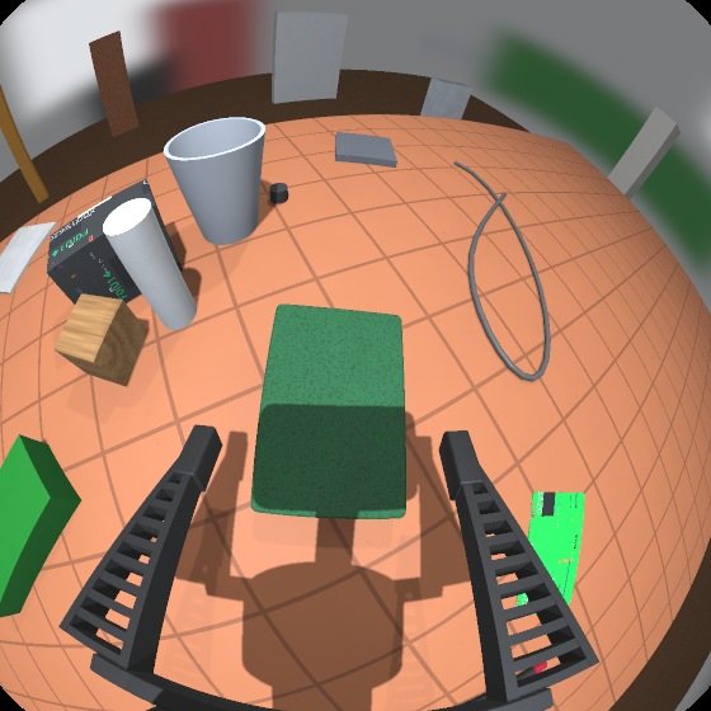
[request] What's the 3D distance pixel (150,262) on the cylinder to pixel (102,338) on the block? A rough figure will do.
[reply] My estimate is 5 centimetres.
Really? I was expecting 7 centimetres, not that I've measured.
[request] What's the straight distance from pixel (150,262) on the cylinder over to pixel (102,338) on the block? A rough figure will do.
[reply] Roughly 5 centimetres.
